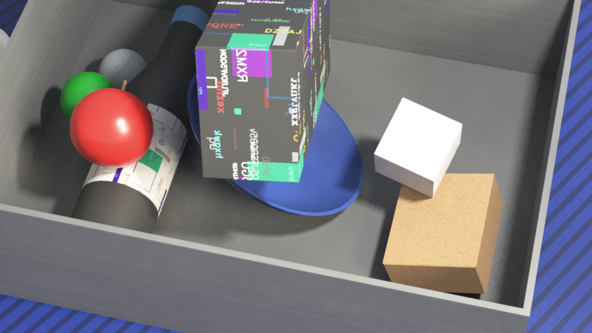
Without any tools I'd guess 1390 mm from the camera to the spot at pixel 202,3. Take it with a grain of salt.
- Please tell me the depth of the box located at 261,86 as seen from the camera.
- 849 mm
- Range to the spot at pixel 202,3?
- 1118 mm
